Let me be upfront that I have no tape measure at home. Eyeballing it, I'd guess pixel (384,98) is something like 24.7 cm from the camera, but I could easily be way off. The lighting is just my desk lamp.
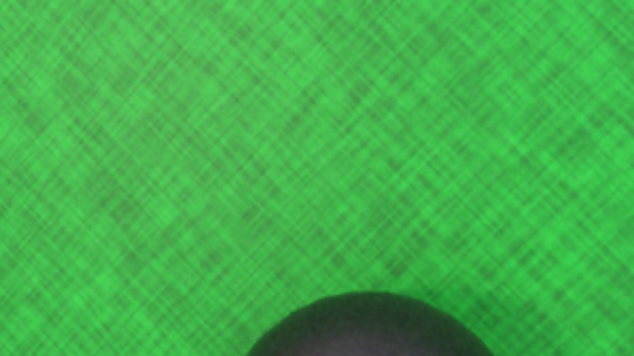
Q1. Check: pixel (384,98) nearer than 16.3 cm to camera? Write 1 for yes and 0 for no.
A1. 0

